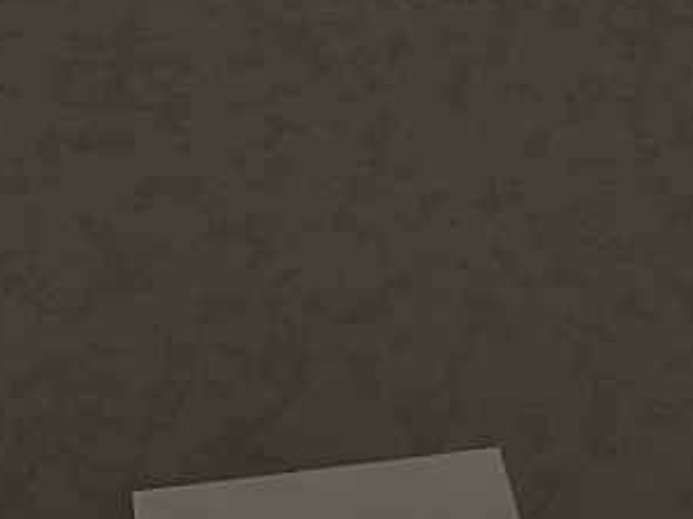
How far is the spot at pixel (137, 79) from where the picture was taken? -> 0.235m
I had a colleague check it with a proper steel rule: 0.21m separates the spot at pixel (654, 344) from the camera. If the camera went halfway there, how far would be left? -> 0.105m
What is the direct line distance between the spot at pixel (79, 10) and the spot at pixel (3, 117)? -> 0.031m
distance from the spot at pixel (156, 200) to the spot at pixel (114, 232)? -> 0.01m
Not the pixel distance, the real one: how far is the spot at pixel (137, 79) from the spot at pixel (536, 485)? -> 0.105m
